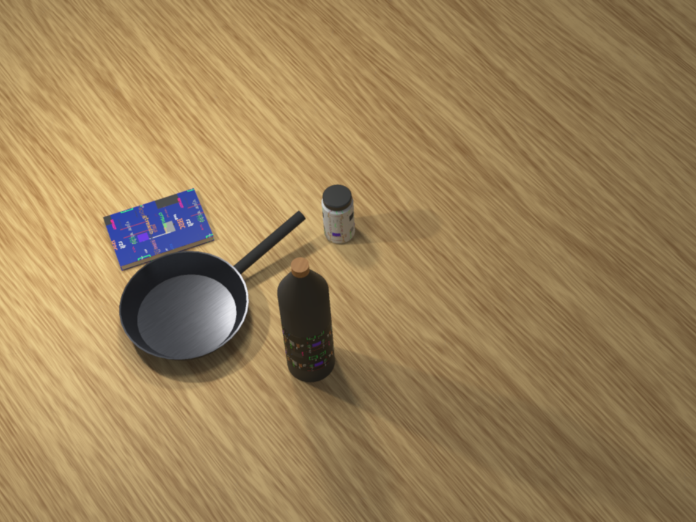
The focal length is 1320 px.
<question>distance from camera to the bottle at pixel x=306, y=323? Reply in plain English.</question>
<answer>Somewhere near 2.23 m.</answer>
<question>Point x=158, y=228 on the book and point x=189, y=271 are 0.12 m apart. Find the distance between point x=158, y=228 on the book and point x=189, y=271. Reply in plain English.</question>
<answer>0.12 m, as you mentioned.</answer>
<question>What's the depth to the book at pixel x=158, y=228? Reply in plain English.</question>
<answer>That's 2.62 m.</answer>
